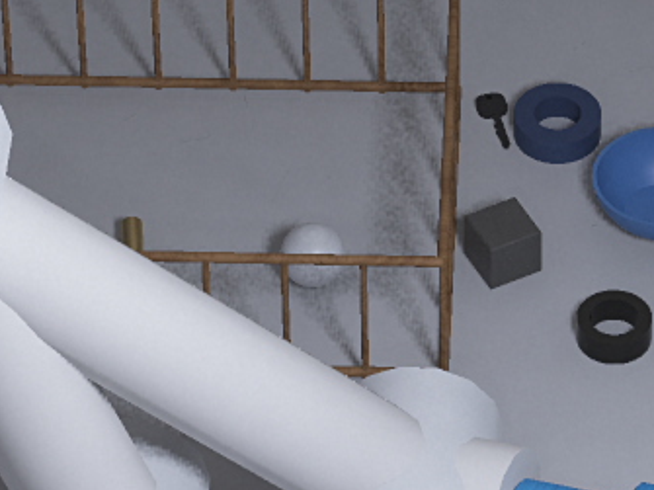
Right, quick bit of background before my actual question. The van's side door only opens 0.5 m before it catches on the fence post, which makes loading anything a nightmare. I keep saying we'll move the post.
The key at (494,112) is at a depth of 4.43 m.
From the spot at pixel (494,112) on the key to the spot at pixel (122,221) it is 0.27 m.
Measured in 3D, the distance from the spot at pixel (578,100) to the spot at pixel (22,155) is 0.38 m.
